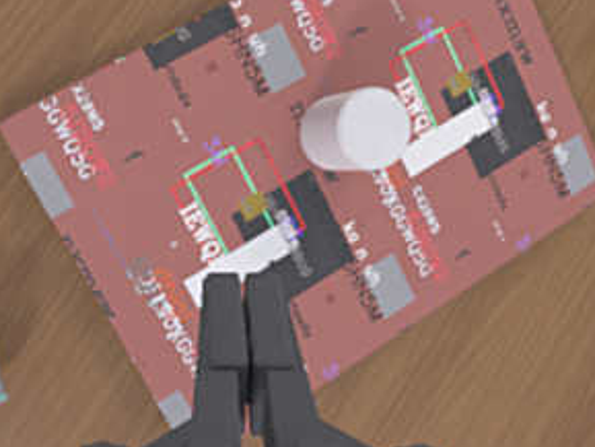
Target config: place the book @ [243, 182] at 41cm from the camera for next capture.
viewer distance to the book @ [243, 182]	31.6cm
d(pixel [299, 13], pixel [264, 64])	2.8cm
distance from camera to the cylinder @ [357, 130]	29.3cm
